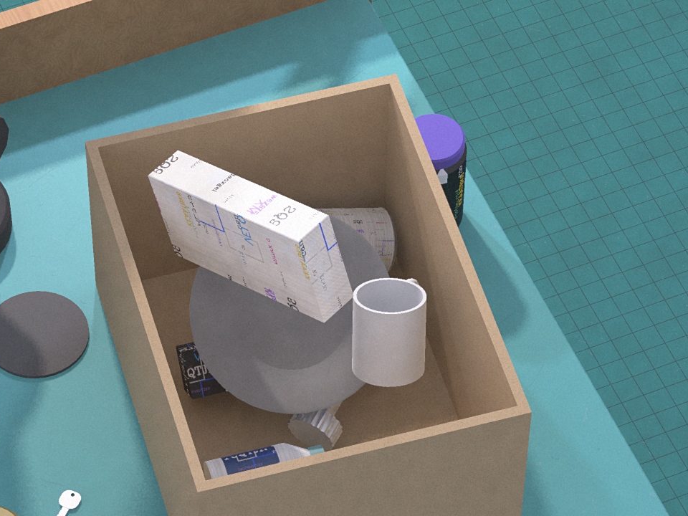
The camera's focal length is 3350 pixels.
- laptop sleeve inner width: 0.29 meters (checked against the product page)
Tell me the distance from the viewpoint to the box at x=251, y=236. Approximately 2.97 meters.
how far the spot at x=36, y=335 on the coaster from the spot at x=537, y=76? Somewhere around 1.34 meters.
